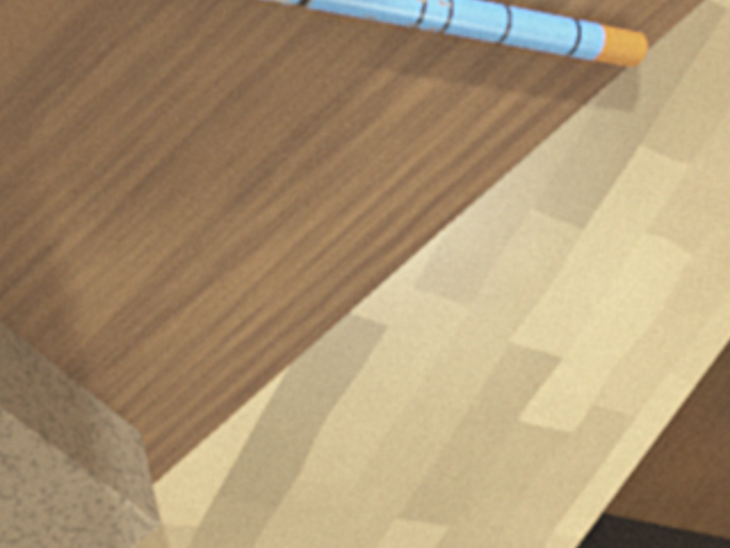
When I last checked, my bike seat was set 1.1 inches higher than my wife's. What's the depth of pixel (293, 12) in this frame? 9.3 inches
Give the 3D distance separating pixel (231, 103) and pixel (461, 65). 2.2 inches
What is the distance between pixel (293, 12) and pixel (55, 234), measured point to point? 2.9 inches
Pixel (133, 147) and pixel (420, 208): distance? 3 inches
